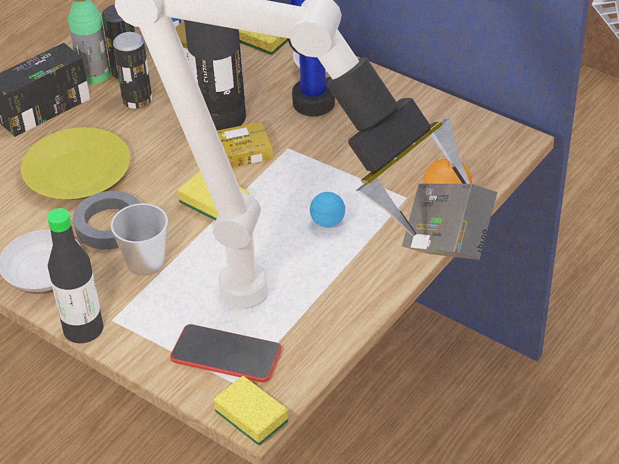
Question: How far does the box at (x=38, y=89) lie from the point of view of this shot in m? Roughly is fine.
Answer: 2.3

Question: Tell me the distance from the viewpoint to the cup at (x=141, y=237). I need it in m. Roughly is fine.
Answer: 2.1

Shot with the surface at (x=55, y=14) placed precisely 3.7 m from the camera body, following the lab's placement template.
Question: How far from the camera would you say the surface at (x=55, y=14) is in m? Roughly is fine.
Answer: 3.7

